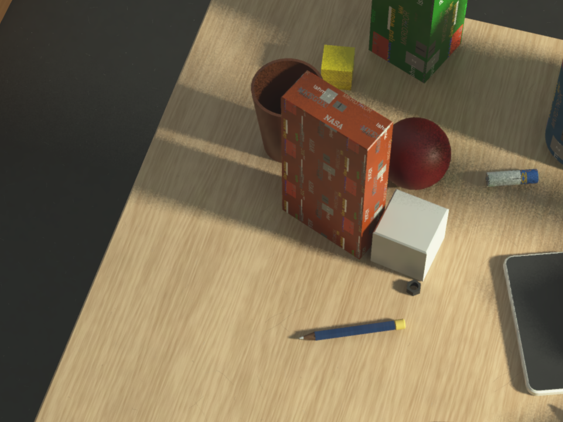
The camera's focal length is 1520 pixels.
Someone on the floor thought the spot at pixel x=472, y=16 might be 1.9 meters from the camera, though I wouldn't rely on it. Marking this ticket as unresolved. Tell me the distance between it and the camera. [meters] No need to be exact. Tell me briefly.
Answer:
It's about 2.8 meters away.
